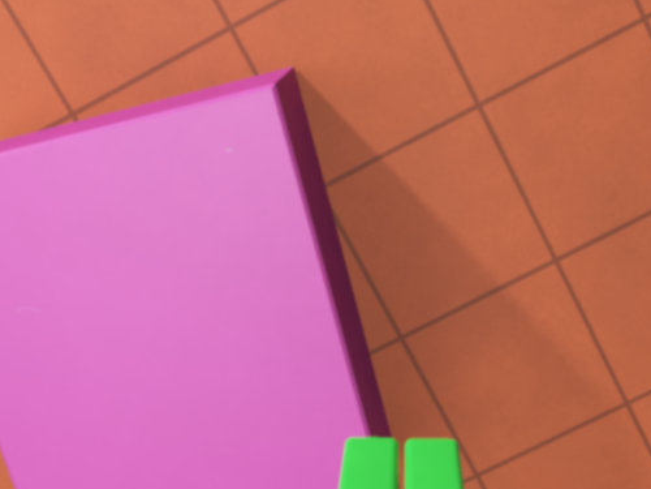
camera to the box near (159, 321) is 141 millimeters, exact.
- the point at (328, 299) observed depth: 139 millimeters
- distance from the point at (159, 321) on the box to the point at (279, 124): 34 millimeters
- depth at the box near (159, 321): 141 millimeters
